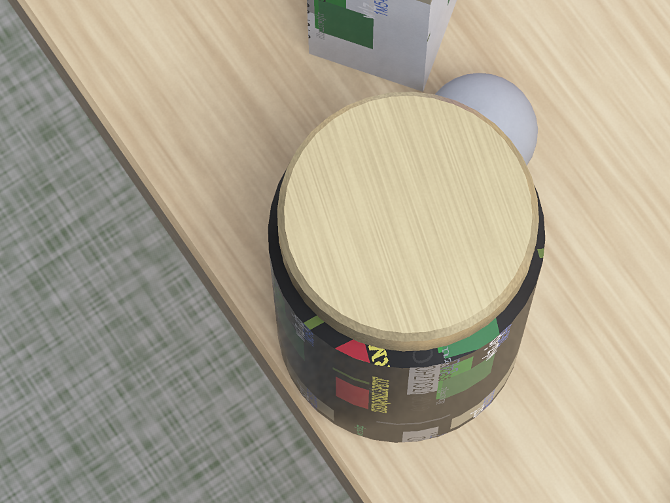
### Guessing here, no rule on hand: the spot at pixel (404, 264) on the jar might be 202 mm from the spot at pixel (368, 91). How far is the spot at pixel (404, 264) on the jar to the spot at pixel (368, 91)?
approximately 162 mm

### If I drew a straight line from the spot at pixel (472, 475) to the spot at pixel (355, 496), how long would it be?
approximately 40 mm

